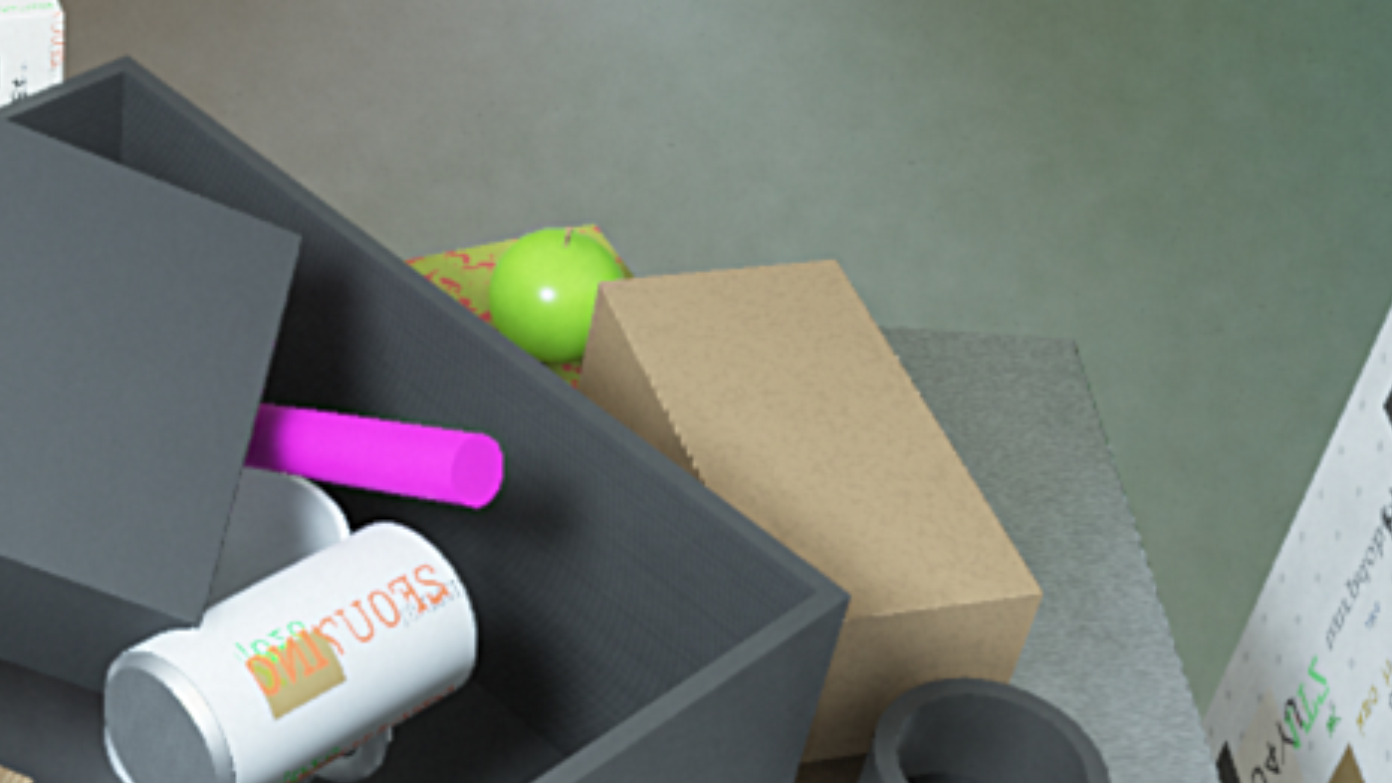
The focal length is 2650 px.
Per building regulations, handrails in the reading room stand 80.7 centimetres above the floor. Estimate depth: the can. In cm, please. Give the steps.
Actual size ~ 6.5 cm
Edges: (248, 589), (335, 759)
Size in pixels = sqrt((335 - 248)**2 + (759 - 589)**2) = 191 px
Depth = focal length * actual size / size in pixels = 2650 * 6.5 / 191 = 90.2 cm
